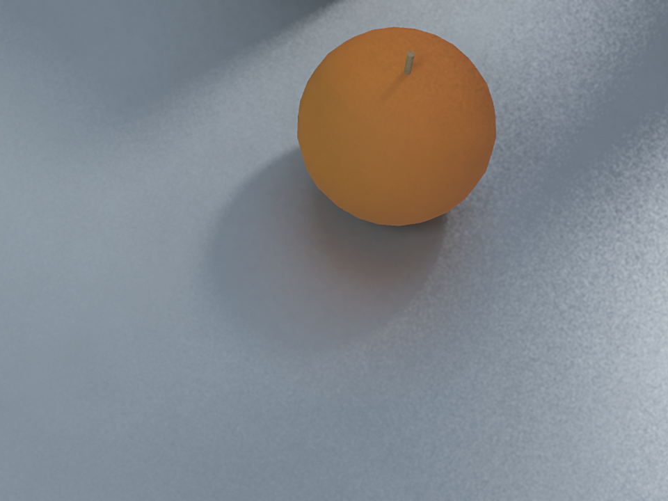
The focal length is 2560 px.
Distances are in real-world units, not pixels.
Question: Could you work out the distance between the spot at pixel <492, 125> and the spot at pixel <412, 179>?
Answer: Just about 0.038 m.

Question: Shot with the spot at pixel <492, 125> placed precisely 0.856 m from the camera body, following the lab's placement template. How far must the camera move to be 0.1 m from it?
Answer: That comes to 0.756 m.

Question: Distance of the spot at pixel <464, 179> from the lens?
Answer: The camera is 0.85 m from the spot at pixel <464, 179>.

